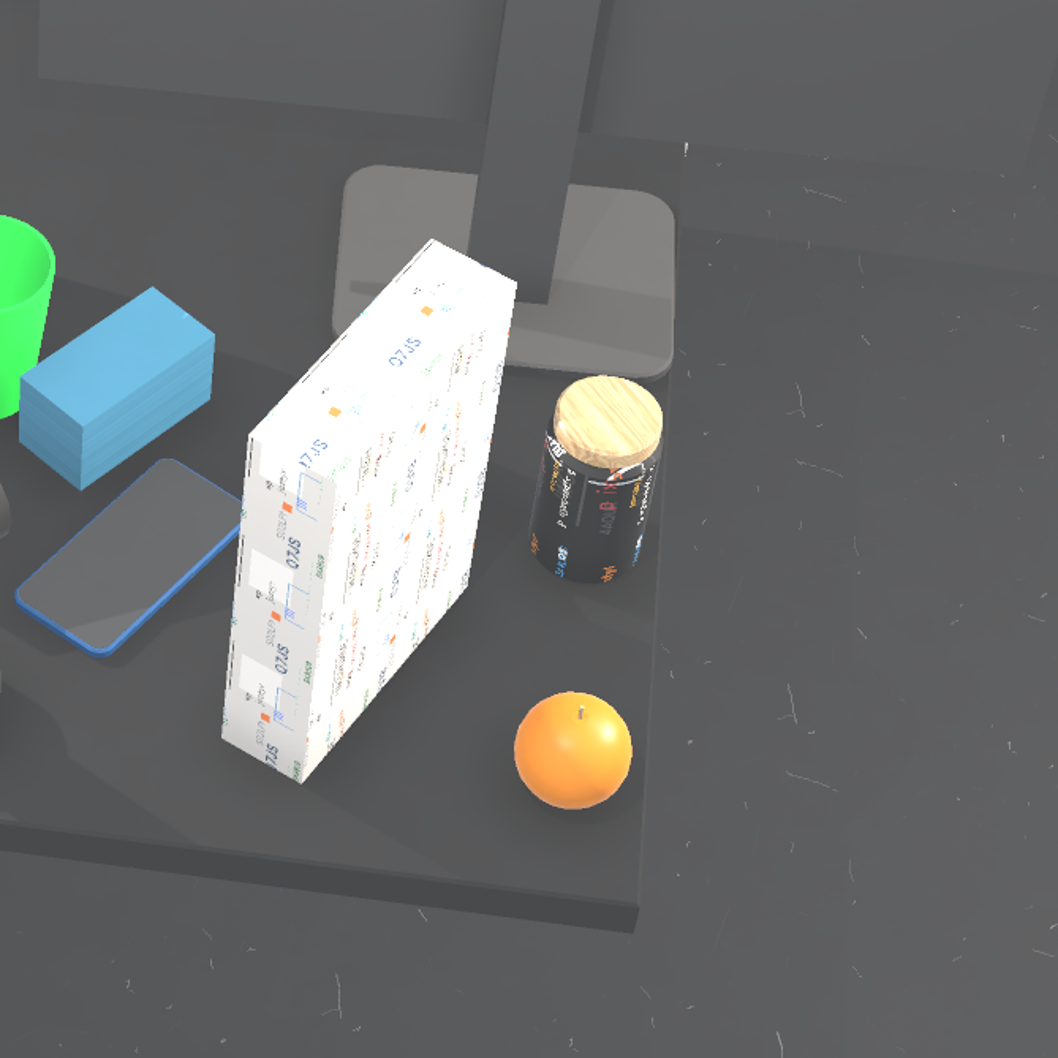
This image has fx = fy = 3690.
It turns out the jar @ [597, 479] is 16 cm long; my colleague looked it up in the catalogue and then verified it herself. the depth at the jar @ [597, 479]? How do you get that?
Physical span ≈ 16.0 cm, as given
Endpoints: (576, 580), (616, 378)
Span in the image = √((616 − 576)² + (580 − 378)²) = 206 px
Distance = focal length × physical span / span in the image = 3690 × 16.0 / 206 = 286.6 cm
